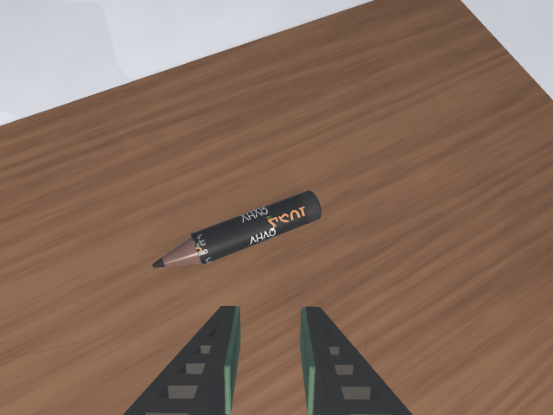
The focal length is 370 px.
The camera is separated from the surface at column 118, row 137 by 21 centimetres.
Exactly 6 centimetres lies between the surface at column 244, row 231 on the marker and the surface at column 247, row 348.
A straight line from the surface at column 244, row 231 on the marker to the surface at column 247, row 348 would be 6 centimetres long.
